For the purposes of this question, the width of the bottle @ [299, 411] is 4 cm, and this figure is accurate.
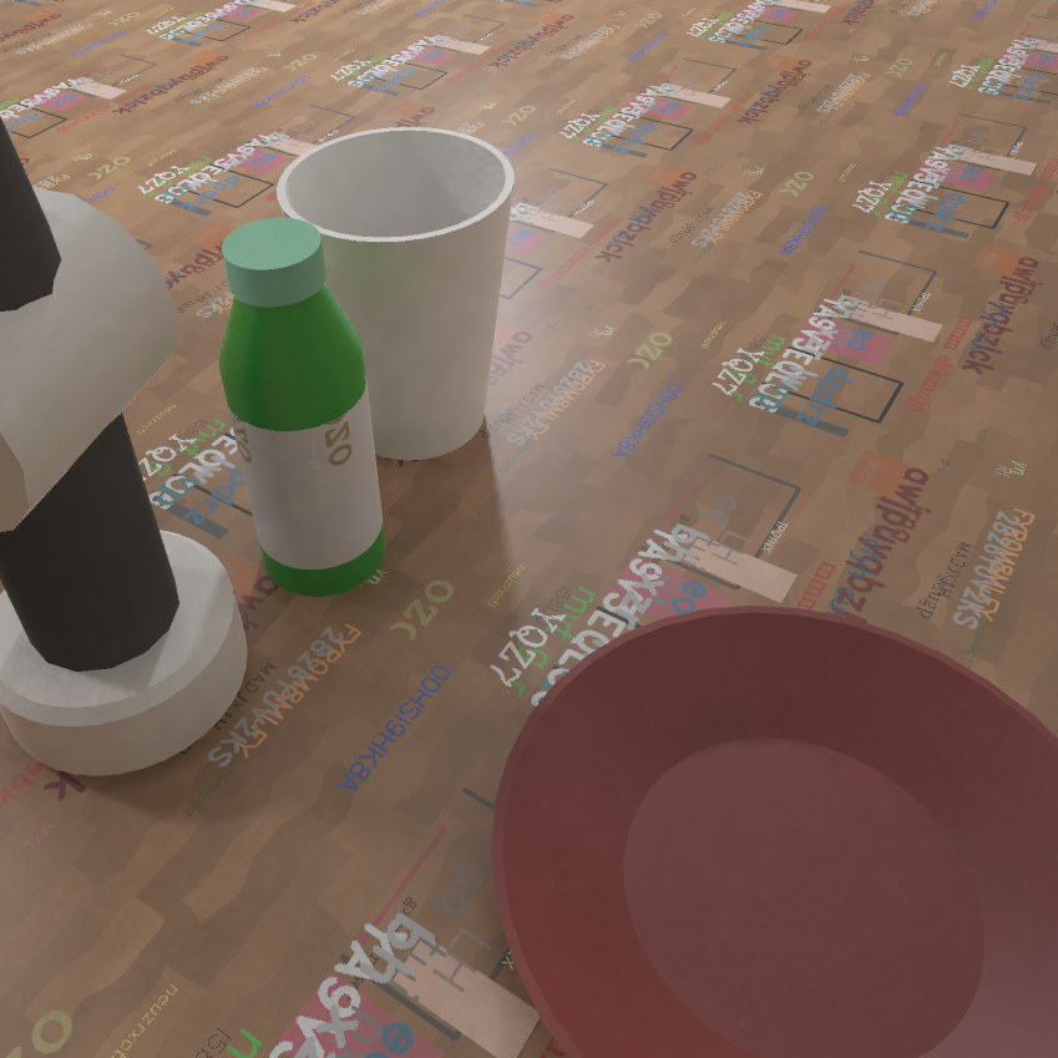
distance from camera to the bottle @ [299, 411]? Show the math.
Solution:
Physical size = 4.0 cm (your figure)
Opposite edges: (231, 420), (366, 393)
Size in the image = sqrt((366 - 231)**2 + (420 - 393)**2) = 138 px
Focal length ~ 1080 px
Depth = focal length * physical size / size in the image = 1080 * 4.0 / 138 = 31.3 cm
